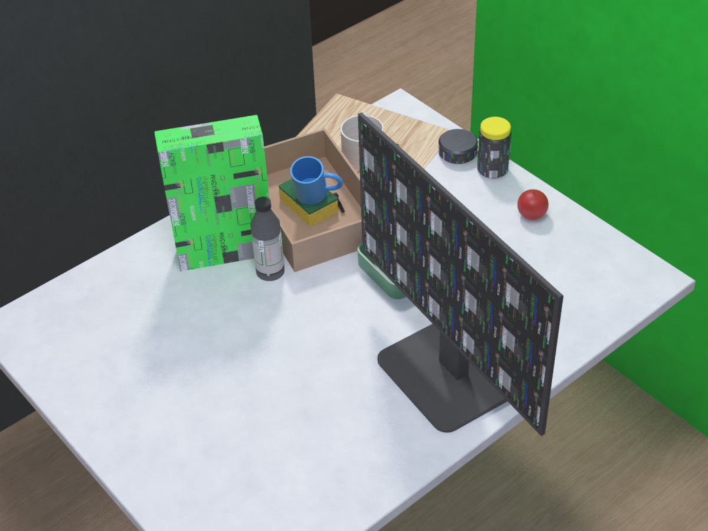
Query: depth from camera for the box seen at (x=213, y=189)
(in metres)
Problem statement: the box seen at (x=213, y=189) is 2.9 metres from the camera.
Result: The camera is 2.9 metres from the box seen at (x=213, y=189).
